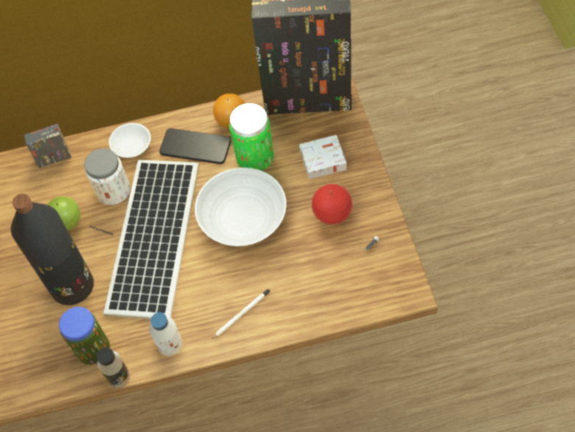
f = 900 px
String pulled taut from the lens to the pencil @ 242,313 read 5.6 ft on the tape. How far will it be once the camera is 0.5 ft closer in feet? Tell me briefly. It works out to 5.1 ft.
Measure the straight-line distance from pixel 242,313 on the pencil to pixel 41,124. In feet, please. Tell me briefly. 3 ft
